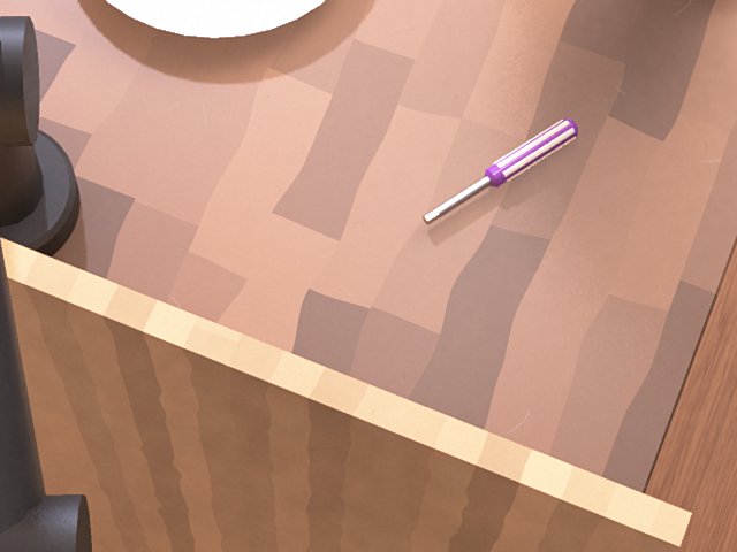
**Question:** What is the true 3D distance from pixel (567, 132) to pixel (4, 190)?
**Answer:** 40 cm.

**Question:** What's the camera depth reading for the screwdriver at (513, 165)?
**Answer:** 138 cm.

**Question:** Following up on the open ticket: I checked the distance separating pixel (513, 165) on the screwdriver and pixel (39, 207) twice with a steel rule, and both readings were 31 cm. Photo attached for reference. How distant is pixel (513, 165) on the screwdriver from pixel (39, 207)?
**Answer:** 31 cm.

